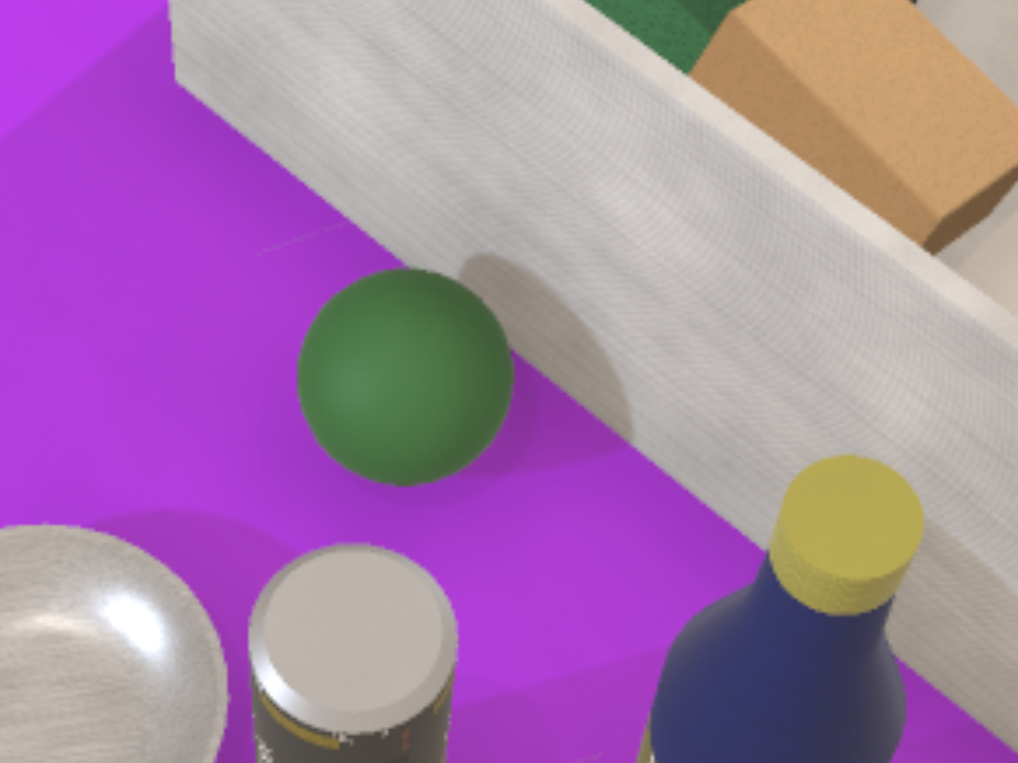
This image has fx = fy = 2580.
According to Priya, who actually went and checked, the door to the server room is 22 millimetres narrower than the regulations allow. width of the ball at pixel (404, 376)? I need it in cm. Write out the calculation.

Depth ~ 77.8 cm
Edges: (299, 378), (512, 378)
Size in pixels = 512 - 299 = 213 px
Real size = depth * size in pixels / focal length = 77.8 * 213 / 2580 = 6.4 cm
